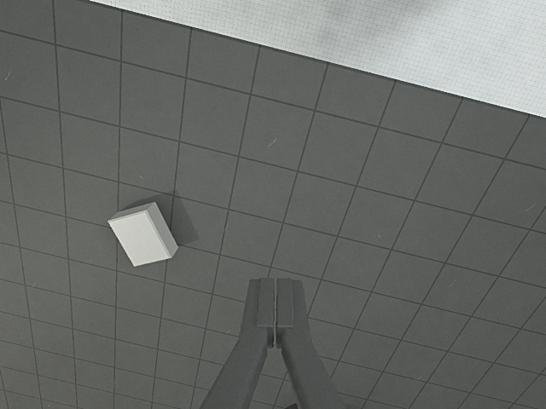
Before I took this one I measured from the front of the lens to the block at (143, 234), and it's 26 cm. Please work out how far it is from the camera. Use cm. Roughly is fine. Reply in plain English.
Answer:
26 cm.
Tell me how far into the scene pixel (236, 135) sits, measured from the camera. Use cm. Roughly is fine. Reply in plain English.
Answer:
The depth is 24 cm.
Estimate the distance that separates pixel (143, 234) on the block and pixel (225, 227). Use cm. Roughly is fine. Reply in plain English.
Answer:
Straight line: 7 cm.
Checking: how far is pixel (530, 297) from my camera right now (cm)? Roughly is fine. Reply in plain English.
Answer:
The depth is 27 cm.
